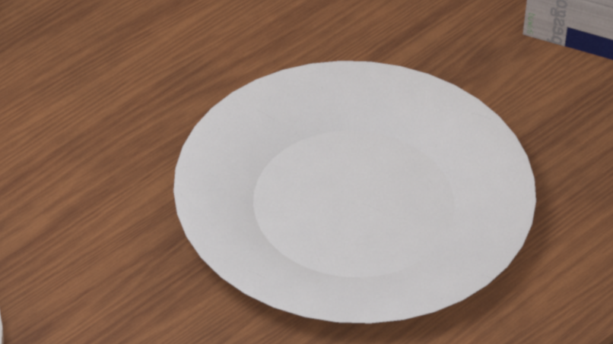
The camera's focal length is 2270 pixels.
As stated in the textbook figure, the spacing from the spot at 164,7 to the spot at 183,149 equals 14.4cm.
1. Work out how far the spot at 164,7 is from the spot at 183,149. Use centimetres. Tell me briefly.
14.4cm, as you mentioned.
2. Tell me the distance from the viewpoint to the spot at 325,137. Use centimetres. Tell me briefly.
132cm.
